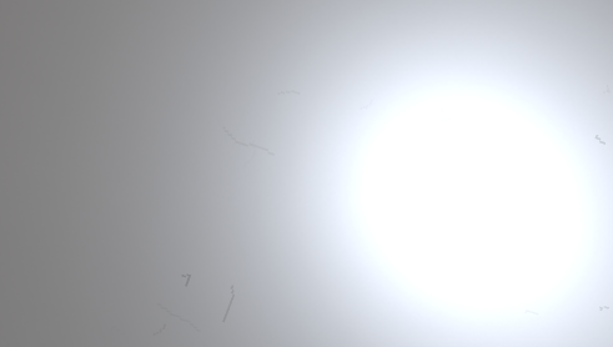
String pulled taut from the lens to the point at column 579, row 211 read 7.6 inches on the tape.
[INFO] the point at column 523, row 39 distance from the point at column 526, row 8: 0.3 inches
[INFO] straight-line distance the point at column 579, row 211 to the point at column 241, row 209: 3.8 inches
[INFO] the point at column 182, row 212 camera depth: 7.1 inches
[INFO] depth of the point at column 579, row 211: 7.6 inches
